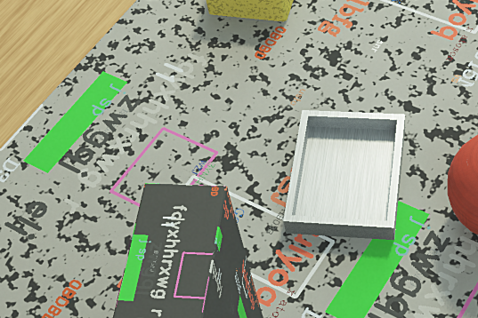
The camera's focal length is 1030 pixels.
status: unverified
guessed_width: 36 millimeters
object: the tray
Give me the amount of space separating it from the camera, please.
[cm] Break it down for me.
Real size ≈ 7.7 cm
Edges: (292, 168), (400, 179)
Size in the image = √((400 - 292)² + (179 - 168)²) = 109 px
Depth = focal length · real size / size in the image = 1030 · 7.7 / 109 = 72.8 cm
